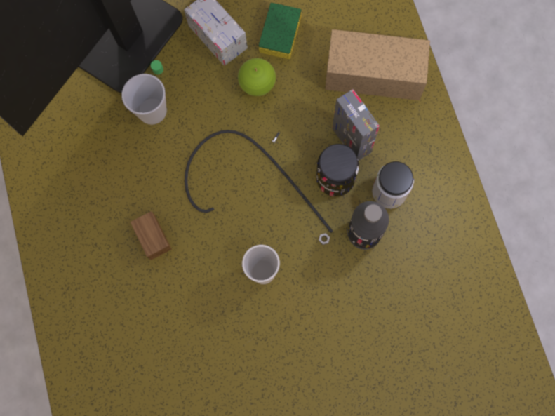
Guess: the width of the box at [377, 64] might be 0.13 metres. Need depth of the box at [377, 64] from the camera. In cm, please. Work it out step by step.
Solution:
Physical span ≈ 12.4 cm
Edge pixels: (374, 95), (381, 35)
Span in the image = √((381 - 374)² + (95 - 35)²) = 60 px
Focal length ≈ 800 px
Depth = focal length · physical span / span in the image = 800 · 12.4 / 60 = 165.3 cm
